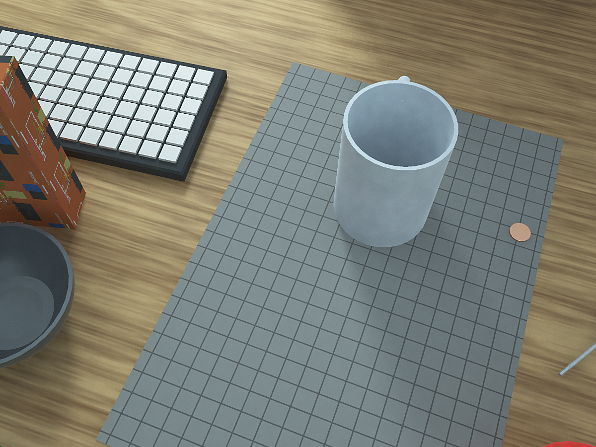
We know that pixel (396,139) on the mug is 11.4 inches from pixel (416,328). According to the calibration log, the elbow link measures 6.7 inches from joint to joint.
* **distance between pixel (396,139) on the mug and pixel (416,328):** 11.4 inches
